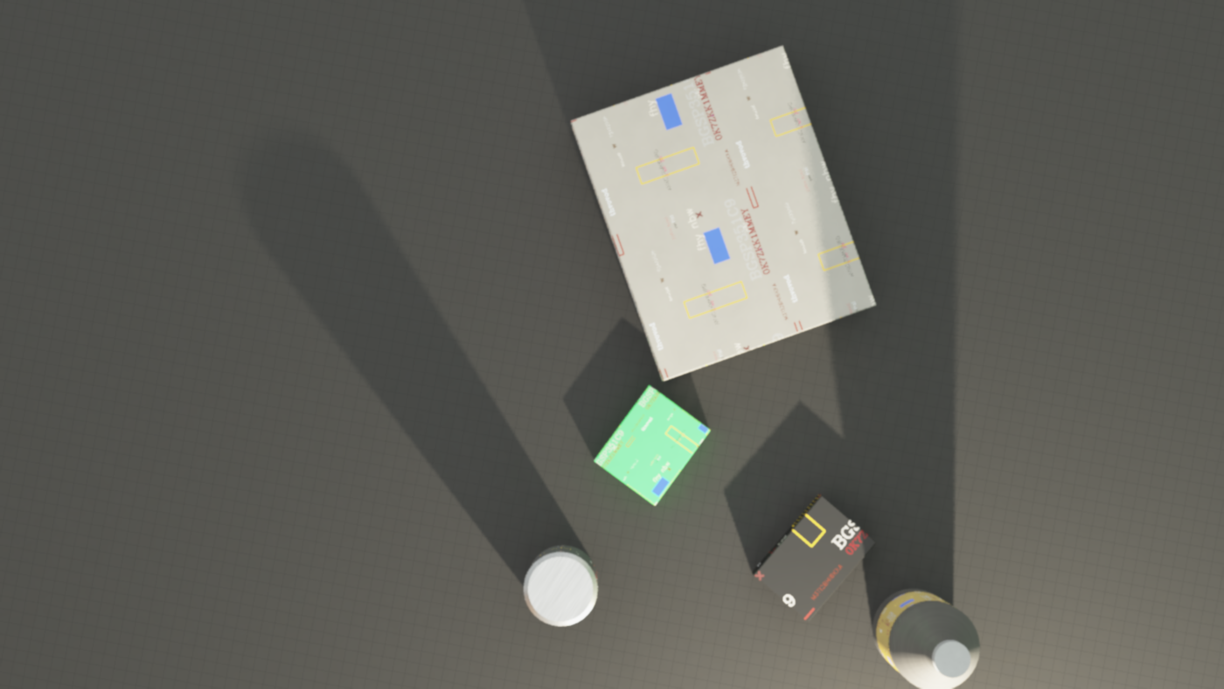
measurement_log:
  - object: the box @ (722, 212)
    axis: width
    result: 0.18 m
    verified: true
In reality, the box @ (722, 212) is 0.18 m wide.
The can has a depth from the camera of 2.14 m.
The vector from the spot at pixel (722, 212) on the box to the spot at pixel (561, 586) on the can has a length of 0.32 m.
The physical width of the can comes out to 0.06 m.
